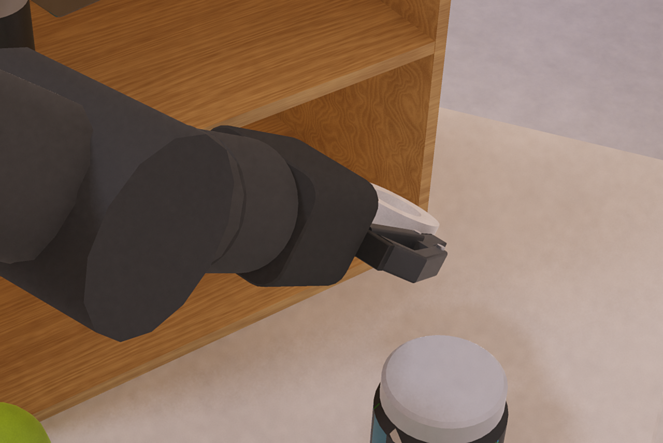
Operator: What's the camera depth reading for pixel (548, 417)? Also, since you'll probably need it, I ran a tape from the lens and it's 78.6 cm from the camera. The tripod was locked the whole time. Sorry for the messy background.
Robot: I'll go with the given 78.6 cm.
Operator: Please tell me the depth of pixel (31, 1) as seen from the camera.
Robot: 80.4 cm from the camera.
